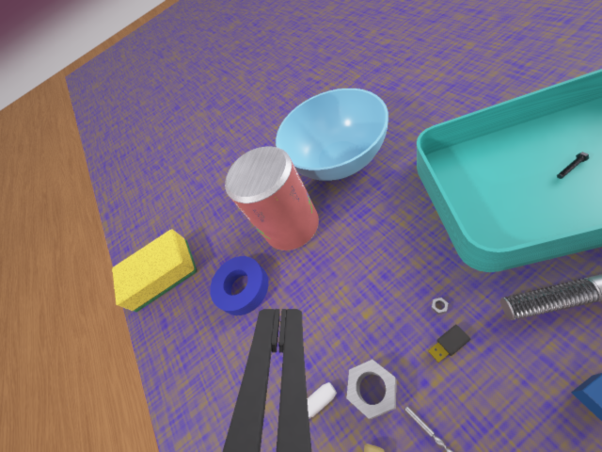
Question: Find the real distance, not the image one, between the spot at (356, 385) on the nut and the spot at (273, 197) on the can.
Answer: 182mm

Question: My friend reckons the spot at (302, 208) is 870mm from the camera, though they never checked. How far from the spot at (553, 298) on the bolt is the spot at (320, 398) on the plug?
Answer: 210mm

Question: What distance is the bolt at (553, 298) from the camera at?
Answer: 242mm

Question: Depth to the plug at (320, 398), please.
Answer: 268mm

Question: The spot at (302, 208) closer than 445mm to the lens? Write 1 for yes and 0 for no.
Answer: 1

